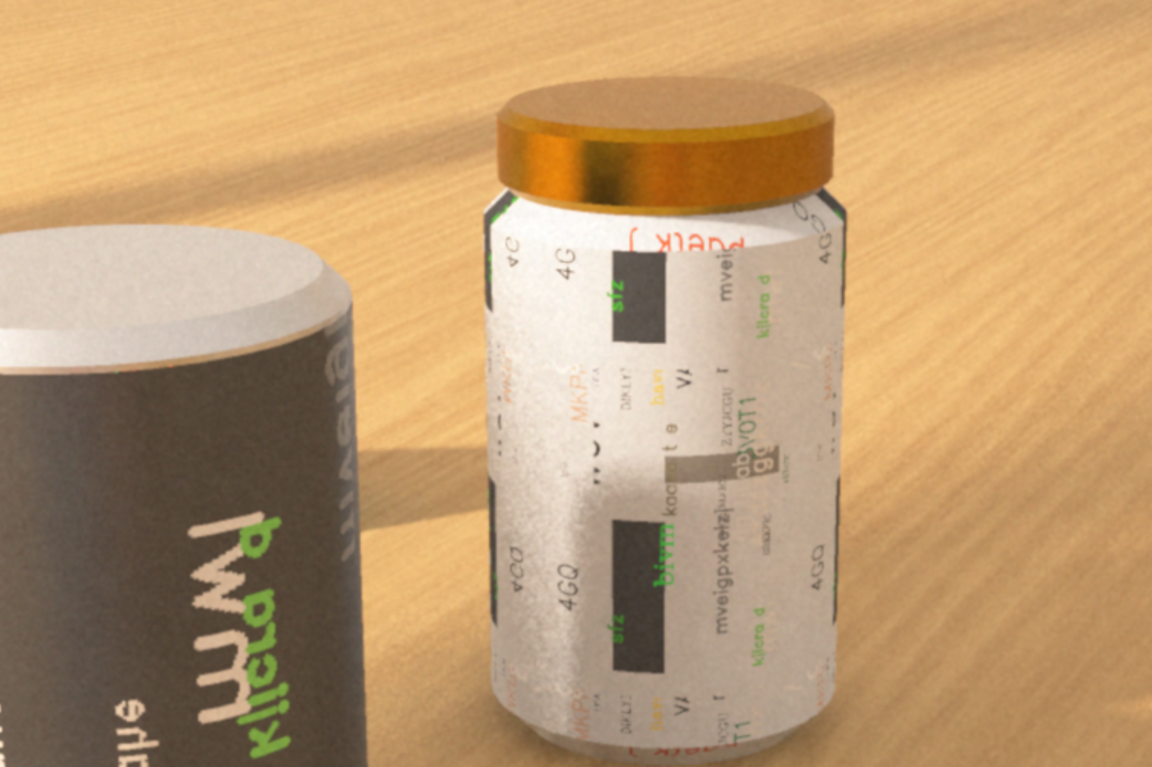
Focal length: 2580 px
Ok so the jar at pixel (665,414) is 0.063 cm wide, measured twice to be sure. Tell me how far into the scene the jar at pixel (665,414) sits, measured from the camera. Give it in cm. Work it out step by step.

0.063 cm can't be right, so I'll go by the picture.
True span ≈ 6.3 cm
Endpoints: (488, 420), (841, 420)
Span in the image = 841 - 488 = 353 px
Depth = focal length × true span / span in the image = 2580 × 6.3 / 353 = 46.0 cm
